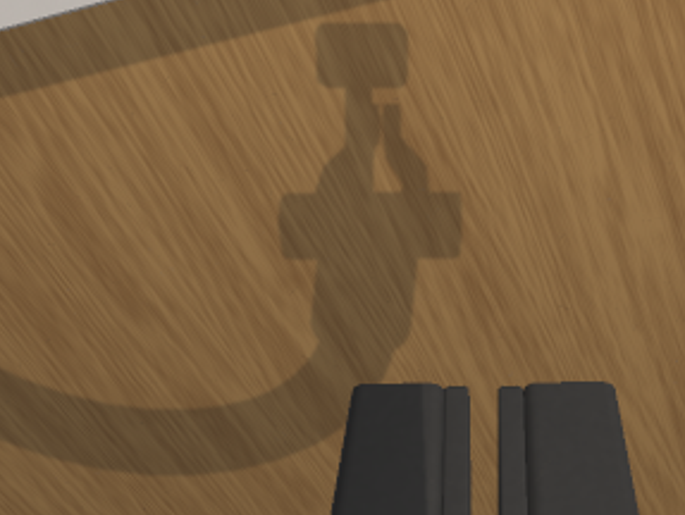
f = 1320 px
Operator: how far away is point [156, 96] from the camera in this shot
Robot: About 121.2 centimeters.
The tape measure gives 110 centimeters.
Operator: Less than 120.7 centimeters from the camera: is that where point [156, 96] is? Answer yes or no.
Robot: Yes.
